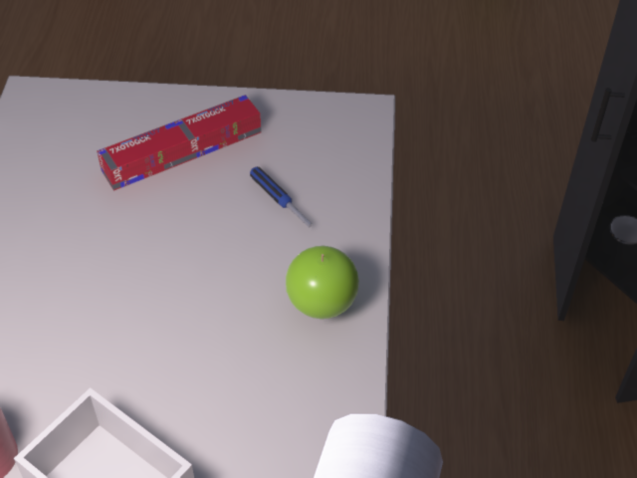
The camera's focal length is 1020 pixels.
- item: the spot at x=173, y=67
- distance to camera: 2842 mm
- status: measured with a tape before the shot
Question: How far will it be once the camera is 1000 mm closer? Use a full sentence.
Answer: That would be 1842 mm.

